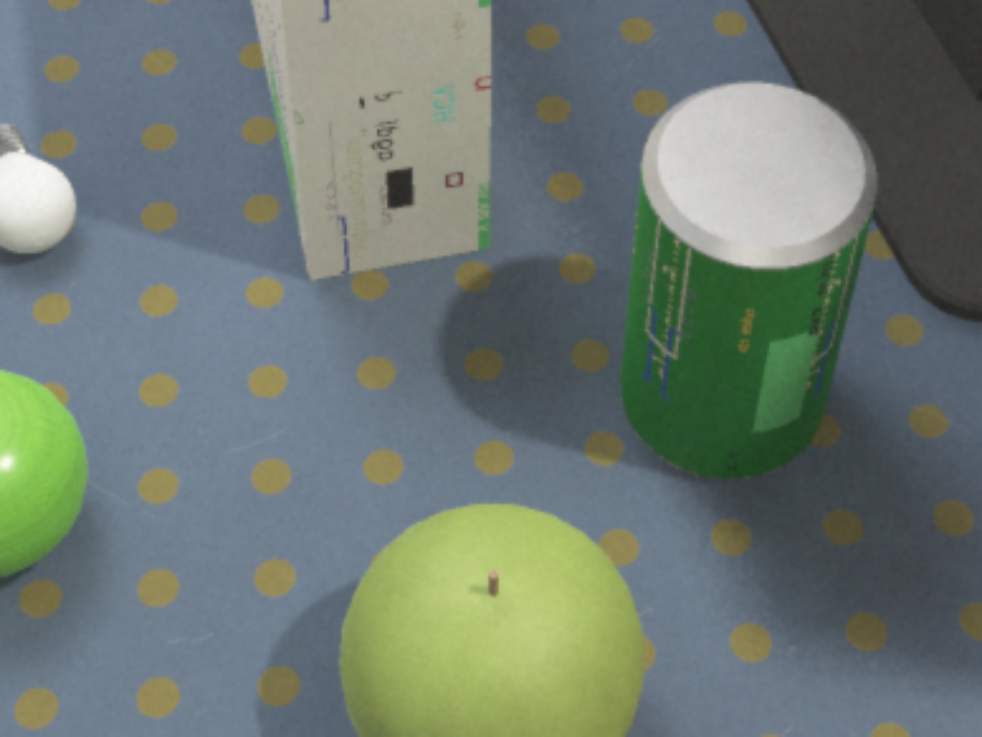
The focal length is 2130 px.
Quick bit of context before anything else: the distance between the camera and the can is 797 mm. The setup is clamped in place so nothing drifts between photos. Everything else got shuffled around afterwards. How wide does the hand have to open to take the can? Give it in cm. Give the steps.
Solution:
Depth = 79.7 cm (your figure)
Edges: (631, 270), (852, 292)
Apparent size = sqrt((852 - 631)^2 + (292 - 270)^2) = 222 px
Actual size = depth * apparent size / focal length = 79.7 * 222 / 2130 = 8.3 cm
